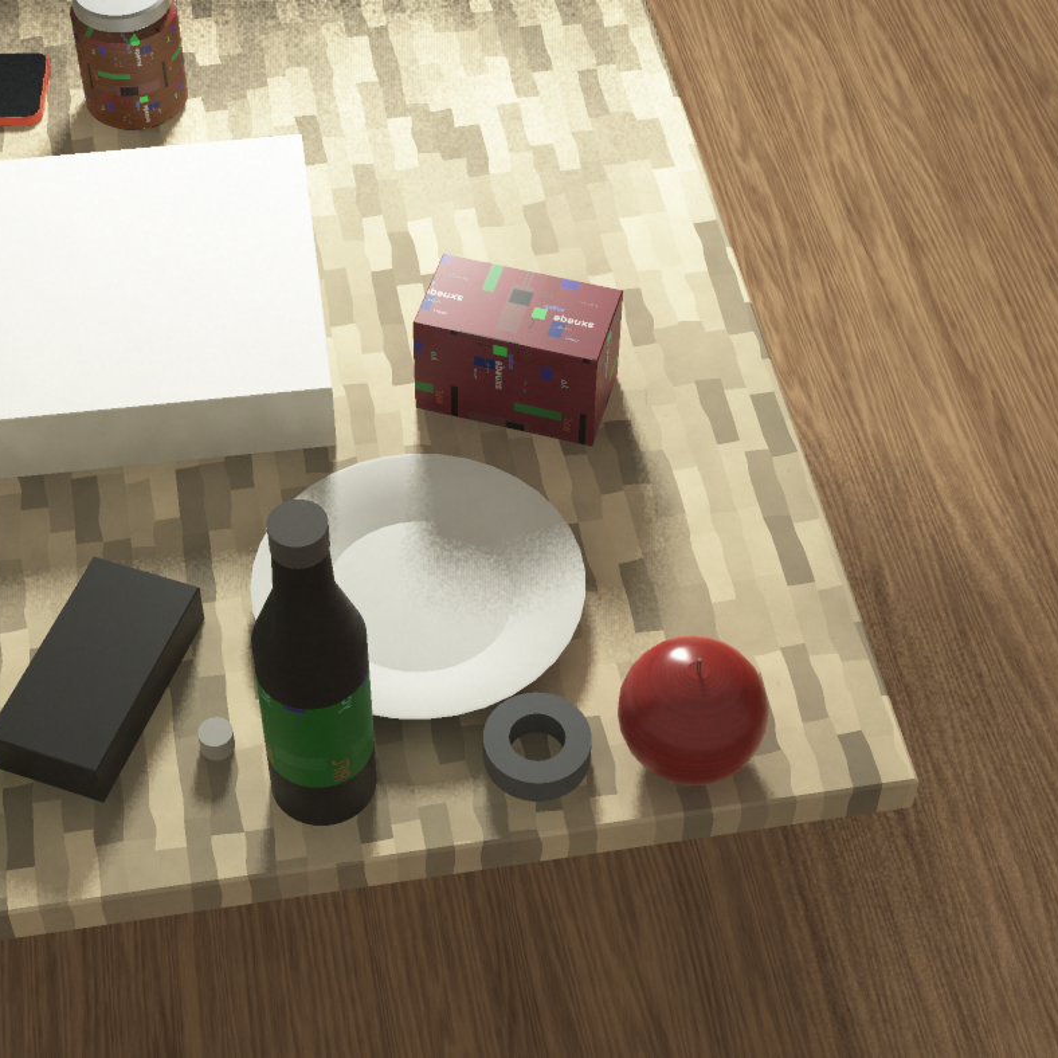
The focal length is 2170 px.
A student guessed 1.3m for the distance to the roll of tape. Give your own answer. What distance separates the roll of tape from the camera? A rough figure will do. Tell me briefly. About 1.2m.
